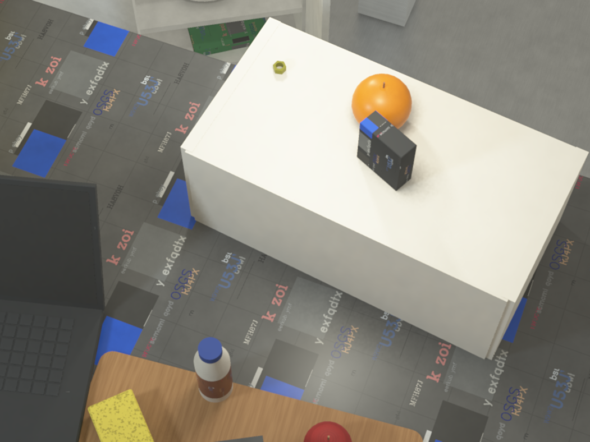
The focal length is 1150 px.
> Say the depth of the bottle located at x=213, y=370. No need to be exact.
Approx. 1.4m
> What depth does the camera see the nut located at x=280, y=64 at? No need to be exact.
Approx. 1.6m
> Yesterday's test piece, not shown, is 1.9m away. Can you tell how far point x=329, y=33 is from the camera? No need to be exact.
Approx. 2.9m
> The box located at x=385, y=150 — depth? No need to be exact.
Approx. 1.4m
